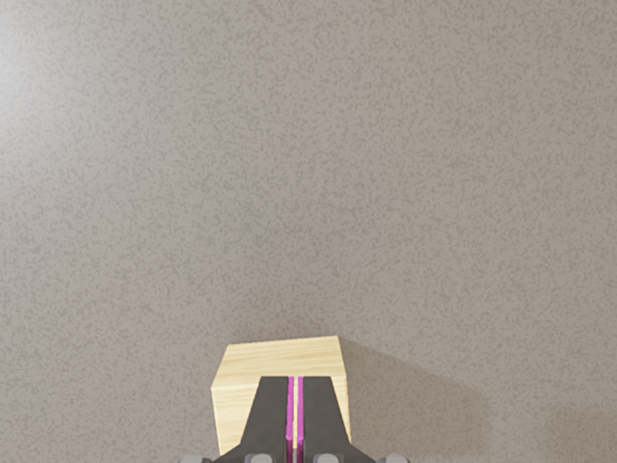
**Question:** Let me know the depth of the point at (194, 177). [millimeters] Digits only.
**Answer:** 184

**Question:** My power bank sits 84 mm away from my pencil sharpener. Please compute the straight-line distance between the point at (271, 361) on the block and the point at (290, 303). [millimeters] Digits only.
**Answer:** 30

